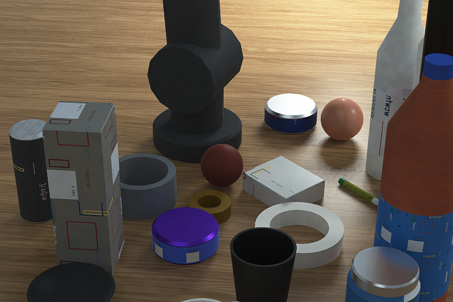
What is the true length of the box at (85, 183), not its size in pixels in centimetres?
19 cm.
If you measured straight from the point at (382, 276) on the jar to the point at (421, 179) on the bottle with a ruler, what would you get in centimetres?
11 cm.
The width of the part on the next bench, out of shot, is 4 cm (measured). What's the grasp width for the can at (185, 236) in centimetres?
8 cm.
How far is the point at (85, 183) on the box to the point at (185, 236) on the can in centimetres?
15 cm.
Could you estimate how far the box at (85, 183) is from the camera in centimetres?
96 cm.
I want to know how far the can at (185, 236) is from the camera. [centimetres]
104 cm.
